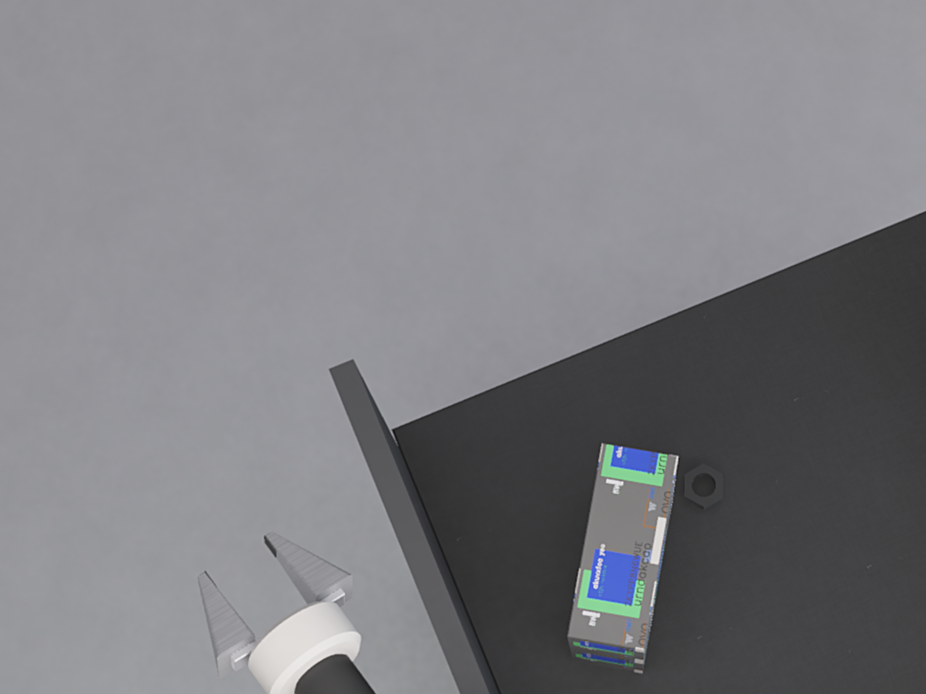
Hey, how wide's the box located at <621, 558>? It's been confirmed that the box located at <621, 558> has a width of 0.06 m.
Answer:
0.06 m wide.
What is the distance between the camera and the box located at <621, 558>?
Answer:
The camera is 1.94 m from the box located at <621, 558>.
